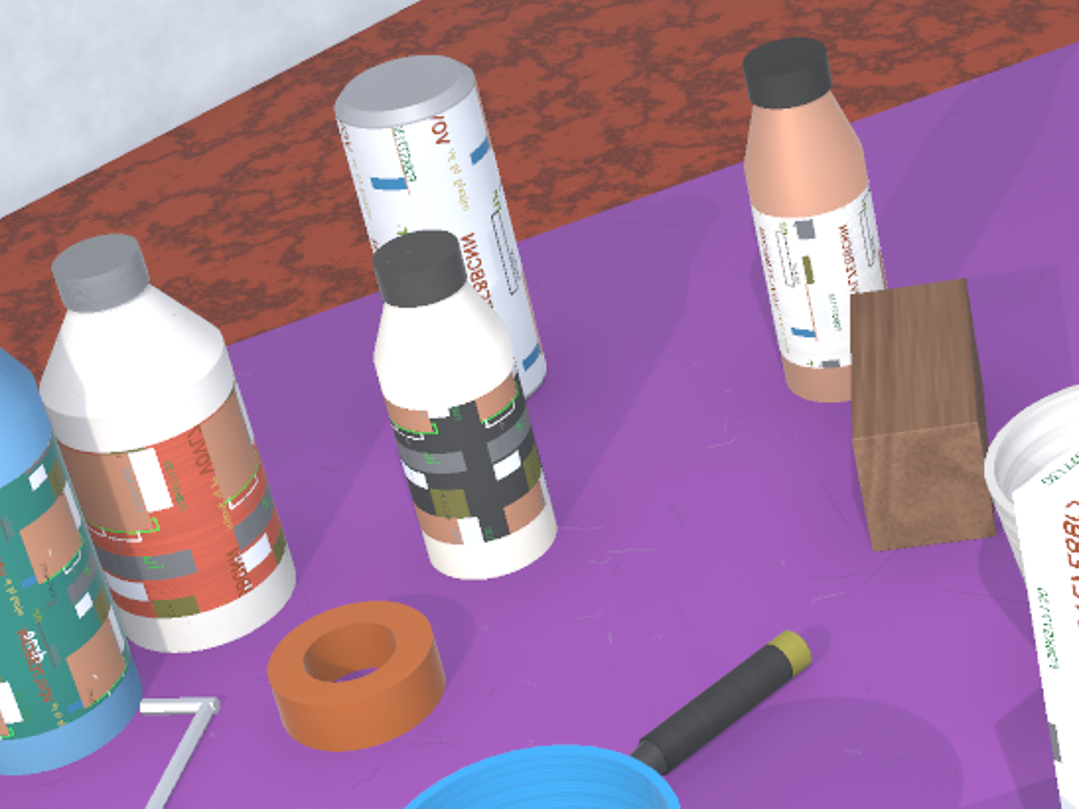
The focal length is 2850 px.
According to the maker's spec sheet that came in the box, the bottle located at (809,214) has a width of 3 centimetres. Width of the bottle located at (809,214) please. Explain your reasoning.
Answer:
Physical size = 3.0 cm, as given
So the width is 3.0 cm.
